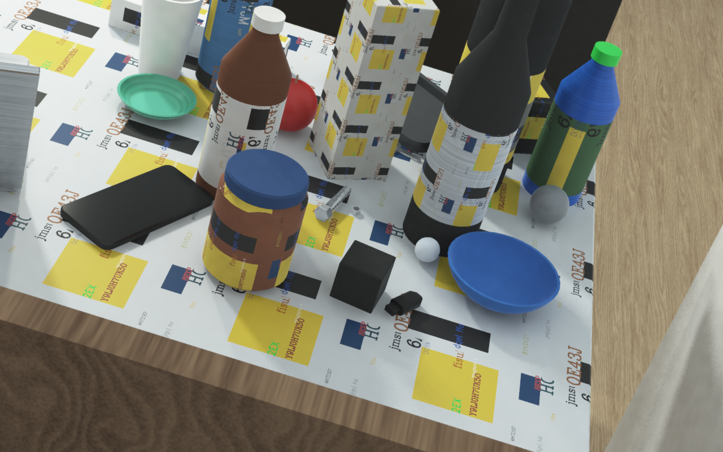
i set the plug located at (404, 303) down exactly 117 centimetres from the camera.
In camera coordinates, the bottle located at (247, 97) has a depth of 117 centimetres.
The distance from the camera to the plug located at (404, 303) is 117 centimetres.
